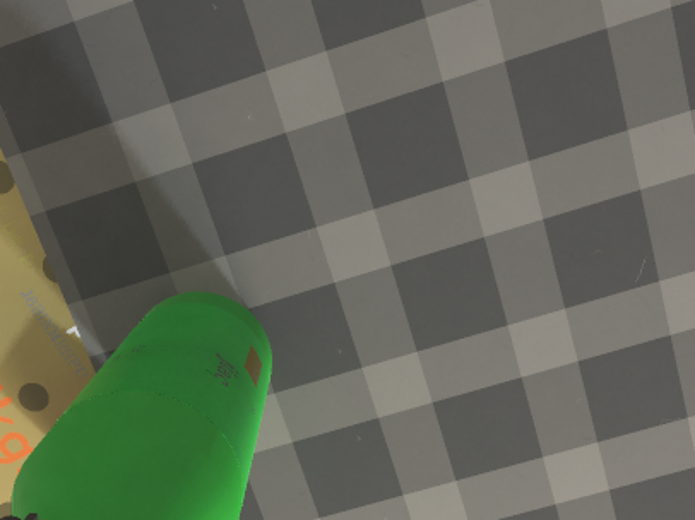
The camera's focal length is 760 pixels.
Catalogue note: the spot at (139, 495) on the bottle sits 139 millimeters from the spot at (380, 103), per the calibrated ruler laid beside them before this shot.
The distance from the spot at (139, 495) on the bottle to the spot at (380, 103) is 139 millimeters.
